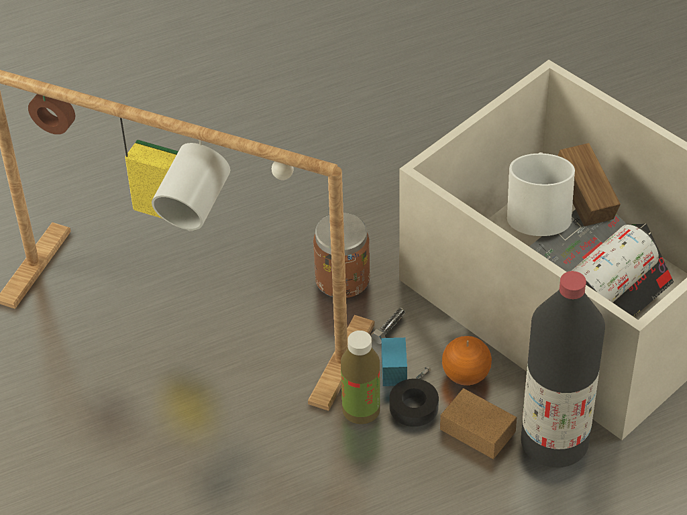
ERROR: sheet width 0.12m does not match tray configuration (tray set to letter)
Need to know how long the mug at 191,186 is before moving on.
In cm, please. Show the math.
Distance from the camera: about 211.4 cm
Edges: (171, 223), (210, 149)
Size in the image = sqrt((210 - 171)^2 + (223 - 149)^2) = 84 px
Focal length: about 1710 px
Actual size = distance from the camera * size in the image / focal length = 211.4 * 84 / 1710 = 10.4 cm
